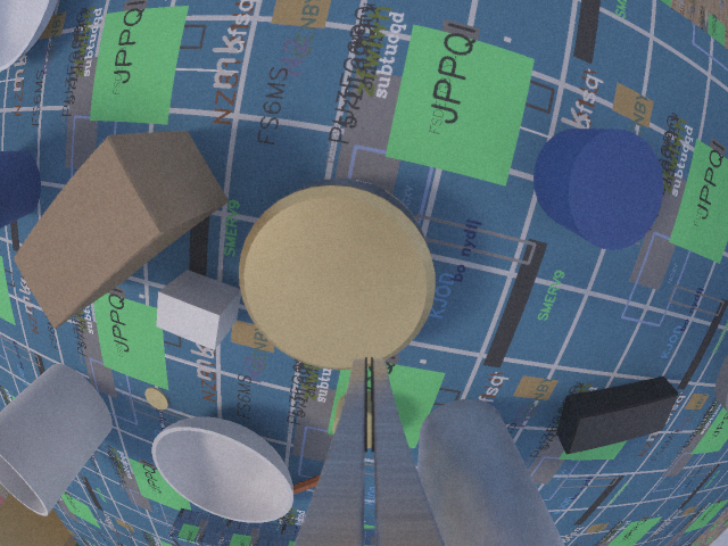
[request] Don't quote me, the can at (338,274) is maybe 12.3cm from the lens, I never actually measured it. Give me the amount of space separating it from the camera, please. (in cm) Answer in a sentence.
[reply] Along the camera's viewing axis, the can at (338,274) is 15cm out.
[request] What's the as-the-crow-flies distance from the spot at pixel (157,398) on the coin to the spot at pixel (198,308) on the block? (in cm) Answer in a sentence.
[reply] The Euclidean distance from the spot at pixel (157,398) on the coin to the spot at pixel (198,308) on the block measures 11.8cm.
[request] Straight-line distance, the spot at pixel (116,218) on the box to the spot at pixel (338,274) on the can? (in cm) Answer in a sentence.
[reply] The vector from the spot at pixel (116,218) on the box to the spot at pixel (338,274) on the can has a length of 9.1cm.
